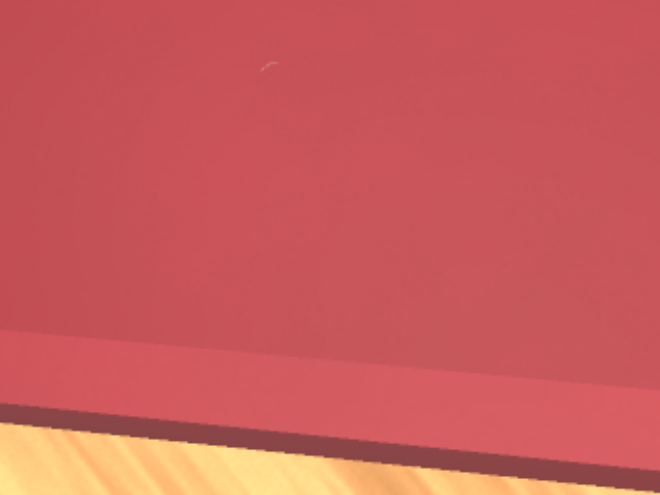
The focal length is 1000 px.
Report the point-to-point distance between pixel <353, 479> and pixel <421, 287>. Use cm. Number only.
2.7
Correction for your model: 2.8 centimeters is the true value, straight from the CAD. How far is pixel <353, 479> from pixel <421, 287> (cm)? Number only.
2.8
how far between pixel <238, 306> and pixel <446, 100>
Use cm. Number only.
4.1
